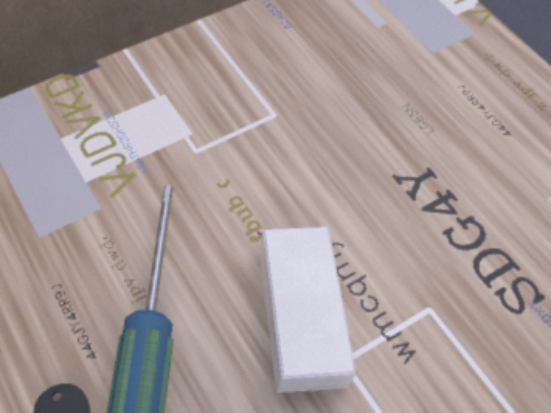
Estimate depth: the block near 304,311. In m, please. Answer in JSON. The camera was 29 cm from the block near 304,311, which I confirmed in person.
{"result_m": 0.29}
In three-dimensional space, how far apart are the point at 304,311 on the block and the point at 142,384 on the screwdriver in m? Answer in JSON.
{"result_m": 0.075}
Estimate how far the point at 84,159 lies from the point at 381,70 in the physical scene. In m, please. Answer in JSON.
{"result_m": 0.177}
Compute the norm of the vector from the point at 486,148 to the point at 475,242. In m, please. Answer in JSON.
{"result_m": 0.06}
